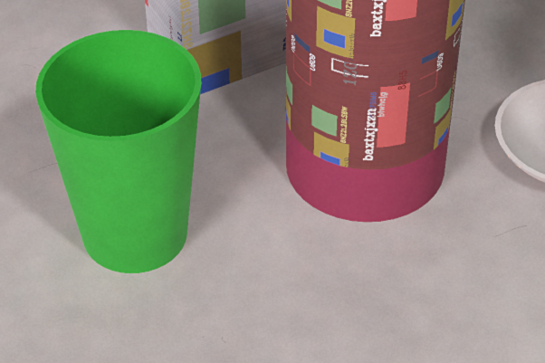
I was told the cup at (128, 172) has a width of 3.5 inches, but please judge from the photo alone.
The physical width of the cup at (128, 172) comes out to 2.8 inches.
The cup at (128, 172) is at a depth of 26.9 inches.
